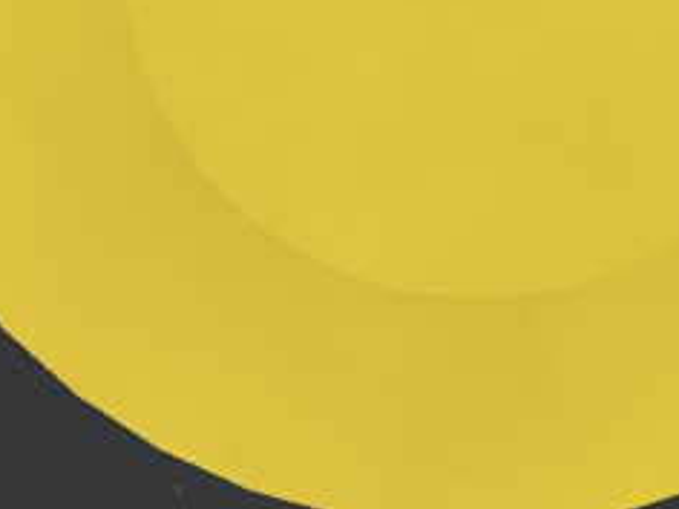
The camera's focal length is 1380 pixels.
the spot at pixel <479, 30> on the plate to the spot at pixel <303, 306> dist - 0.077 metres.
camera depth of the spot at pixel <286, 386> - 0.327 metres.
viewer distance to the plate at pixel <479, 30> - 0.297 metres.
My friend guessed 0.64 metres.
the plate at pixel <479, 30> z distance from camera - 0.297 metres.
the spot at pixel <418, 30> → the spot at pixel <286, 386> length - 0.09 metres.
